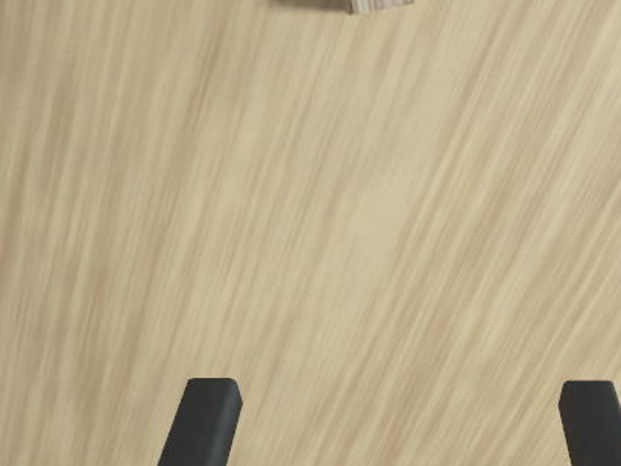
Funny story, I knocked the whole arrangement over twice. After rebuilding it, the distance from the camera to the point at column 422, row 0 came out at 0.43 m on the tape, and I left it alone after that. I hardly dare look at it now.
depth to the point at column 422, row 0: 0.43 m
